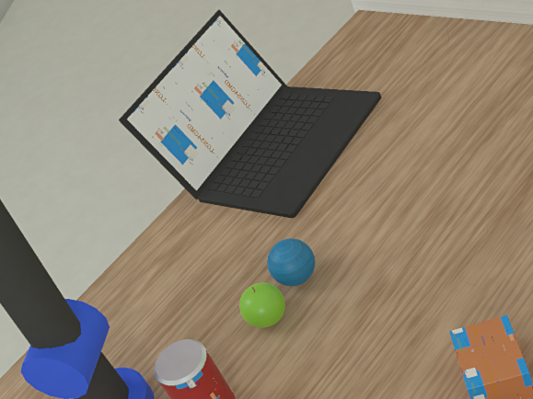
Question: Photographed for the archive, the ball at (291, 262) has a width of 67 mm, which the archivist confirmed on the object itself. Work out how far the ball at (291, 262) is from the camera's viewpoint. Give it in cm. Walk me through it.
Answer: Physical size ≈ 6.7 cm, as given
Endpoints: (267, 262), (314, 262)
Apparent size = 314 − 267 = 47 px
Focal length ≈ 880 px
Depth = focal length × physical size / apparent size = 880 × 6.7 / 47 = 125.4 cm
